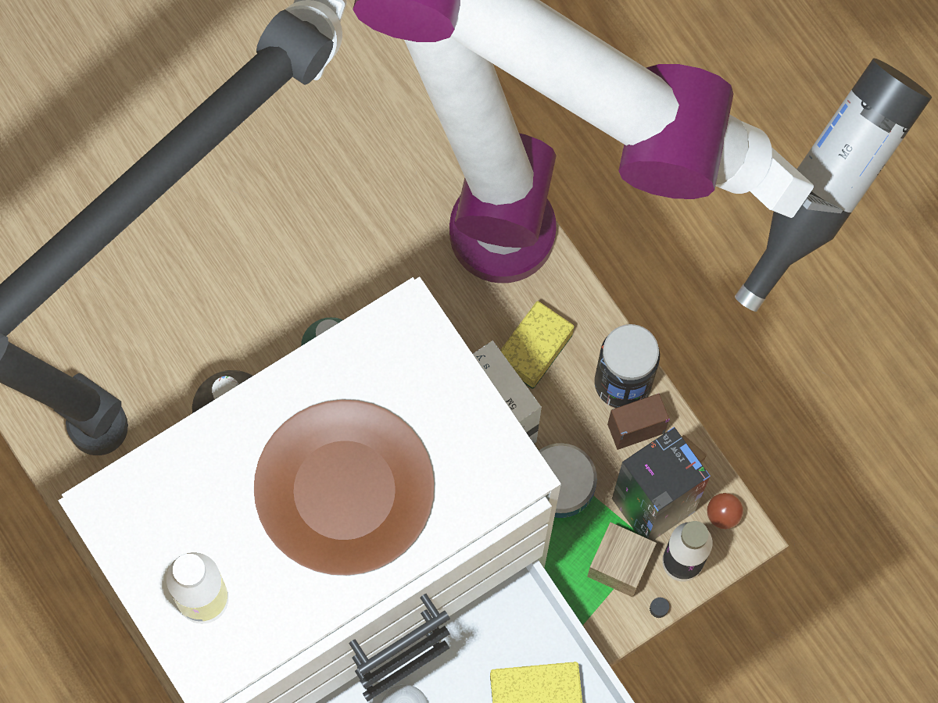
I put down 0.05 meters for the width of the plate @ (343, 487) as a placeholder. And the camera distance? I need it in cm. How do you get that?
True span: about 18.0 cm
Endpoints: (263, 527), (424, 447)
Apparent span = sqrt((424 - 263)^2 + (527 - 447)^2) = 180 px
Focal length: about 2550 px
Distance from the camera = focal length * true span / apparent span = 2550 * 18.0 / 180 = 255.0 cm
